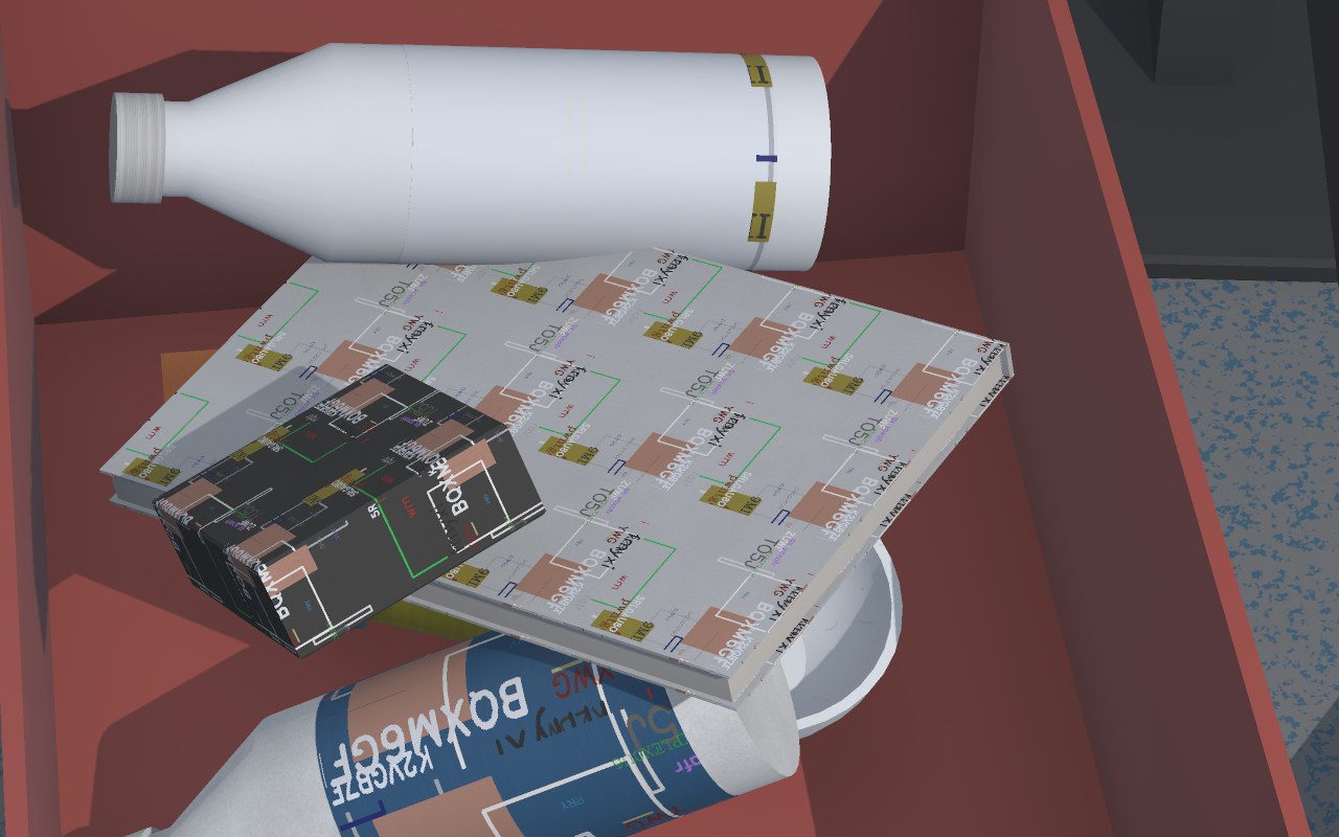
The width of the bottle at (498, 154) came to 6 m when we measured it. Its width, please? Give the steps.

6 m can't be right, so I'll go by the picture.
Depth ~ 130.0 cm
Edges: (467, 264), (472, 46)
Span in the image = sqrt((472 - 467)**2 + (264 - 46)**2) = 218 px
Focal length ~ 4740 px
True span = depth * span in the image / focal length = 130.0 * 218 / 4740 = 6.0 cm
